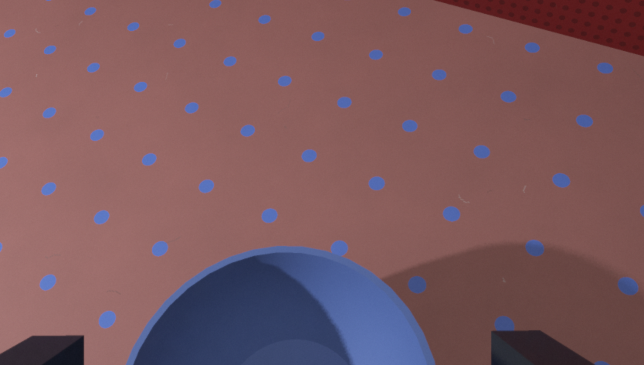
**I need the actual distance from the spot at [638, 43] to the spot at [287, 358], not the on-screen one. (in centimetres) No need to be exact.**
About 54 centimetres.

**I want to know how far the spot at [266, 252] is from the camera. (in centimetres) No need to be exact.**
About 23 centimetres.

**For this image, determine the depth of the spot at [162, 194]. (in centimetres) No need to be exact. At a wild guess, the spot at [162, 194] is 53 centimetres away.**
About 31 centimetres.

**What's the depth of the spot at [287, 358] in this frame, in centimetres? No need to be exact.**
About 24 centimetres.

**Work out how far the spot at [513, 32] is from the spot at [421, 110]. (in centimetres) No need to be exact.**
About 9 centimetres.

